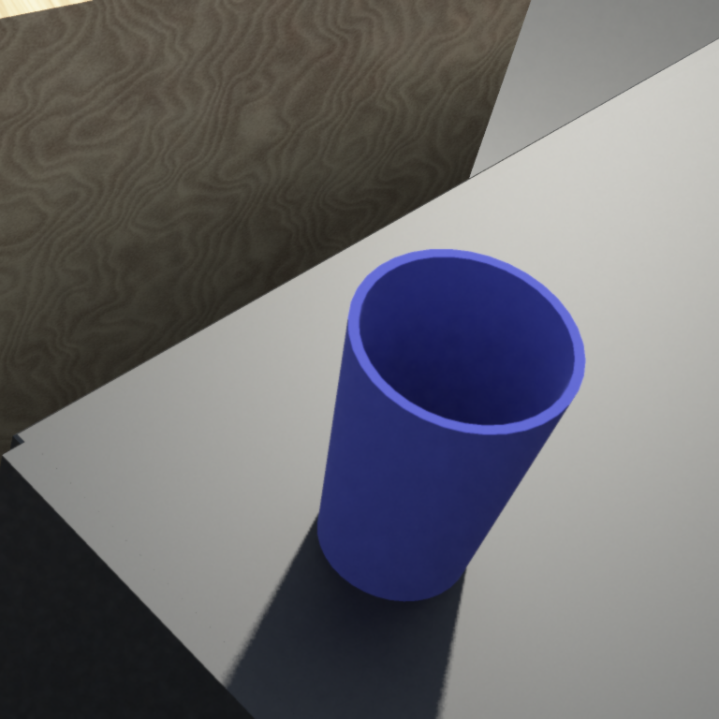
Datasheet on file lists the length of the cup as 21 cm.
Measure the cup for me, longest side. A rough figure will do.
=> Along its longest axis, the cup measures 21 cm.
